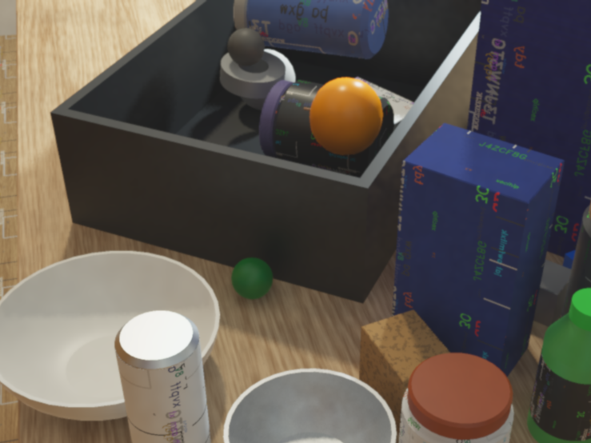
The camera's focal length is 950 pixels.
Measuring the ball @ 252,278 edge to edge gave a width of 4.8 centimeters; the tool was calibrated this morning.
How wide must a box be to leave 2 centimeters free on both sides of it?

That comes to 8.8 centimeters.

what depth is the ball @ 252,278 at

111.3 centimeters.

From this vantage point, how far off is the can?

The depth is 82.8 centimeters.

